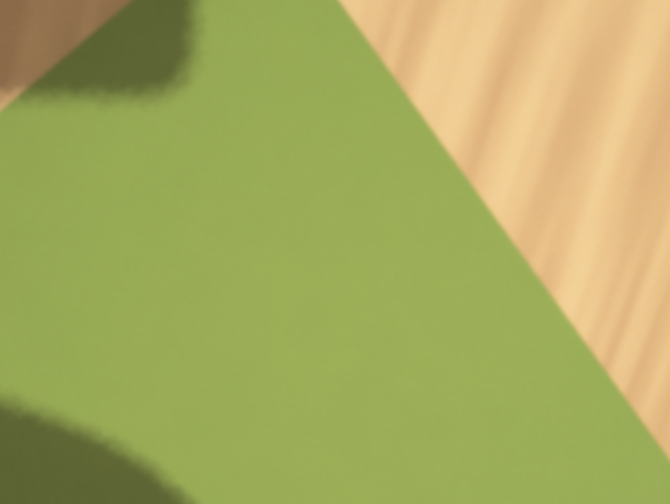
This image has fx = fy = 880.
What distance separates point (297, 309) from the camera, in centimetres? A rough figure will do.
Roughly 12 cm.

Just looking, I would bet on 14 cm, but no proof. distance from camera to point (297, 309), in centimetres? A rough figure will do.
About 12 cm from the camera.

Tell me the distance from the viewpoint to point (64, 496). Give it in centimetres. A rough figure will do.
Close to 13 cm.

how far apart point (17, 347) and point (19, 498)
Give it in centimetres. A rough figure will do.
They're about 2 cm apart.

